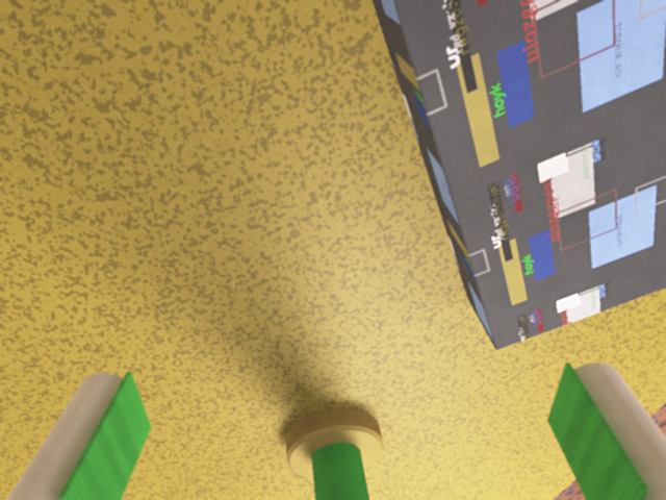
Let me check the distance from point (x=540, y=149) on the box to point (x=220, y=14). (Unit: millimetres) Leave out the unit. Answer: 160
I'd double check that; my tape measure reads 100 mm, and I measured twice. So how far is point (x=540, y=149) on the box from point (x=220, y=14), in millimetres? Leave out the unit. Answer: 100
